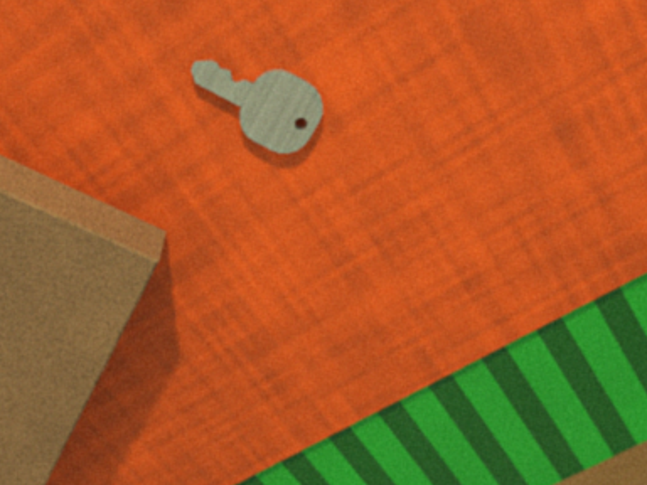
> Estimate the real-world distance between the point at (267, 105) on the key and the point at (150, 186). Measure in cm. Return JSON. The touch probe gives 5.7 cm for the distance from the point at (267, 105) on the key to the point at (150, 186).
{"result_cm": 5.7}
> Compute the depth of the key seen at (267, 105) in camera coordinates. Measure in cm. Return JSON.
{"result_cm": 30.9}
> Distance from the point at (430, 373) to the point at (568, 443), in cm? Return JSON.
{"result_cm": 8.2}
